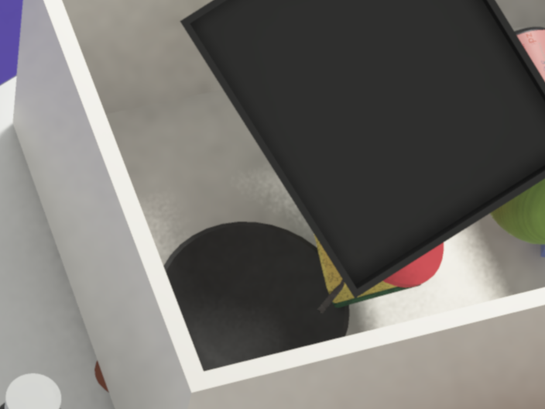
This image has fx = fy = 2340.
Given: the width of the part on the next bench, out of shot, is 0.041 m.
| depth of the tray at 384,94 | 1.33 m |
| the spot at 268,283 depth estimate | 1.46 m |
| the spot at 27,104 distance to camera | 1.45 m |
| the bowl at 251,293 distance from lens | 1.45 m |
